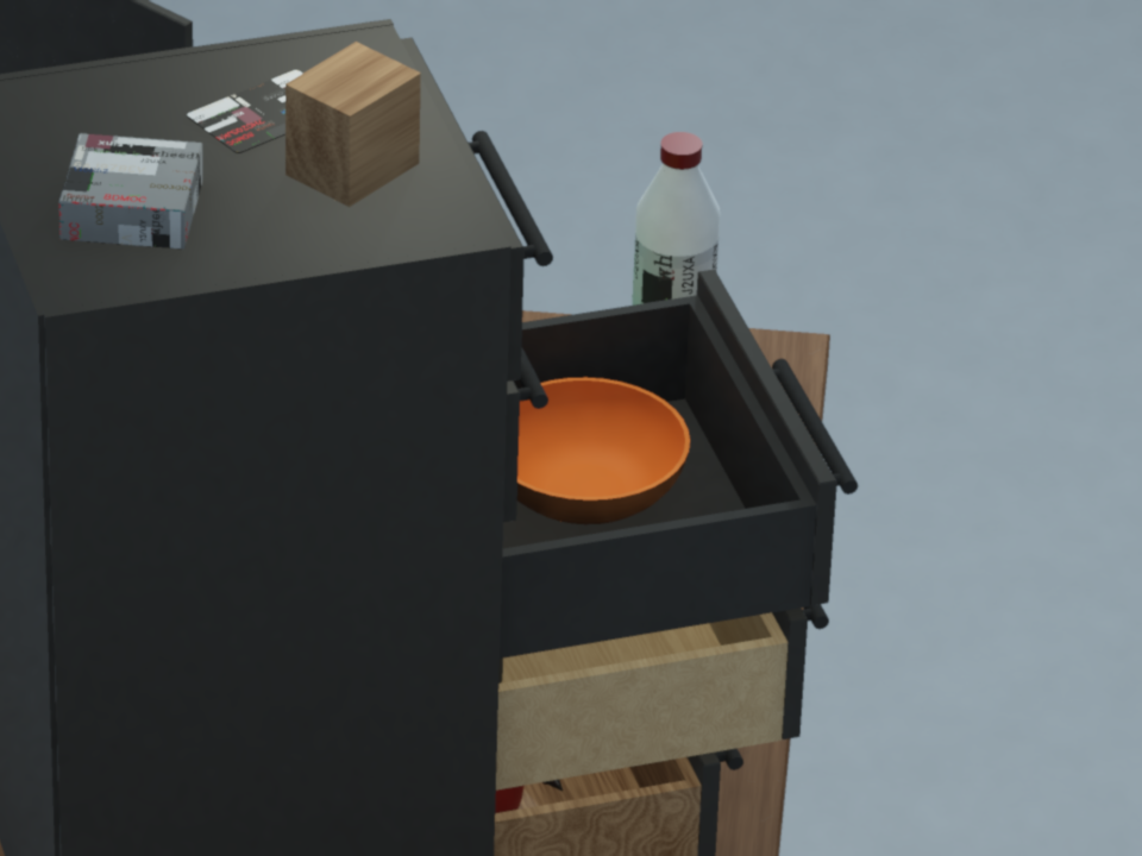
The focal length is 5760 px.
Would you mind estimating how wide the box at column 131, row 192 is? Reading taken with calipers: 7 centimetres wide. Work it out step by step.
Actual size = 7.0 cm, as given
There's nothing to calculate: the width is 7.0 cm.
